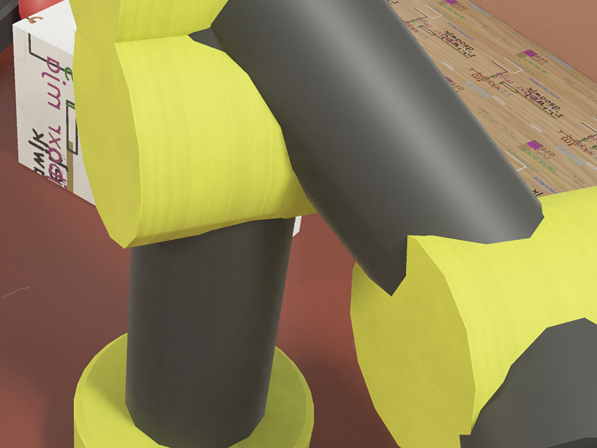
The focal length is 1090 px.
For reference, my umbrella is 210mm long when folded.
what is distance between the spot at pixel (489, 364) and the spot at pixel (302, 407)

About 171mm.

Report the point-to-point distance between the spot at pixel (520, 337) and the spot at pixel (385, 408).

About 71mm.

